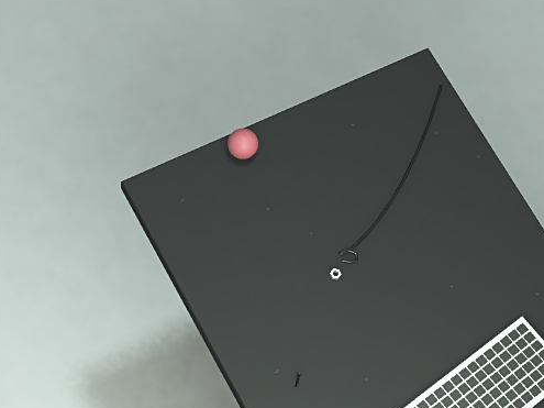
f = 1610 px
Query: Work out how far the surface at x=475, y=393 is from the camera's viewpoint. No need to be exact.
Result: 2.7 m
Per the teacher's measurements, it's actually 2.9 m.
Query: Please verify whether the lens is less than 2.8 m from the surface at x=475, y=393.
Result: no
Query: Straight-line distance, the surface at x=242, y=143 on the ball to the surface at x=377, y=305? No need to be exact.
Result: 0.4 m
